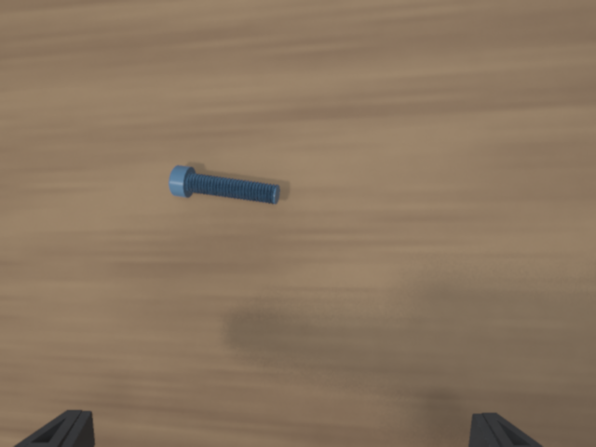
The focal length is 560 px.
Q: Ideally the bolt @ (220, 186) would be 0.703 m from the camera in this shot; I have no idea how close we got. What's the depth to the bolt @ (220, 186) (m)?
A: 0.161 m
